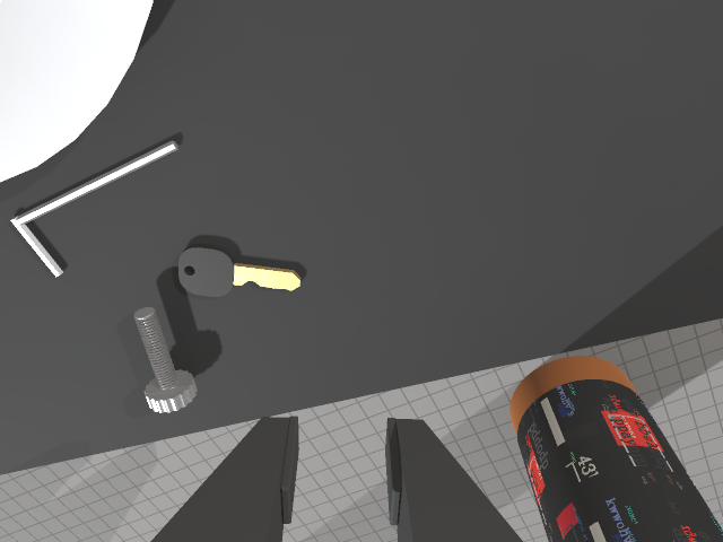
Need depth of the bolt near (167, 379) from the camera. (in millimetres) 228 millimetres
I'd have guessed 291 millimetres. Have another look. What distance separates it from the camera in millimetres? 228 millimetres
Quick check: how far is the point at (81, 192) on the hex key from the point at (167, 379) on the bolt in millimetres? 77 millimetres
